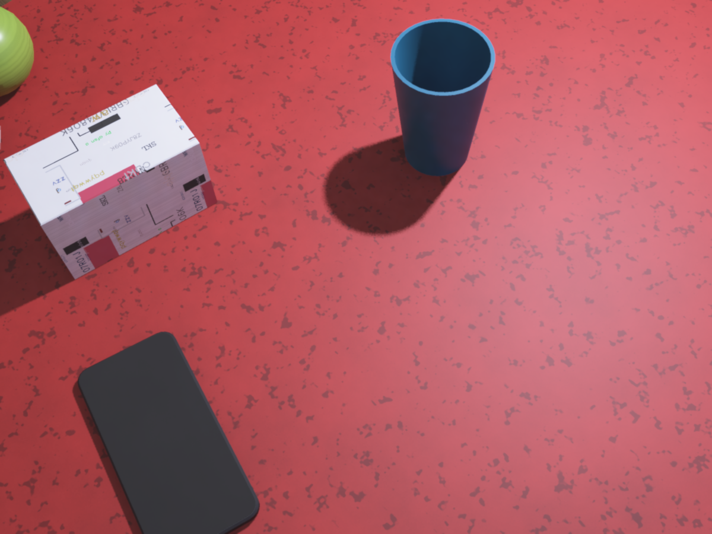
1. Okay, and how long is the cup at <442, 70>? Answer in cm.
12.2 centimeters
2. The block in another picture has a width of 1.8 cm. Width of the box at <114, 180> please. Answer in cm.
12.7 centimeters
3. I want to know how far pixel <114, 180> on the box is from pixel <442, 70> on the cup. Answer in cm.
26.7 centimeters
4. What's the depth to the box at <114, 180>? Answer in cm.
62.6 centimeters
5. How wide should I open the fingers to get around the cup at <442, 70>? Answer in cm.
6.8 centimeters
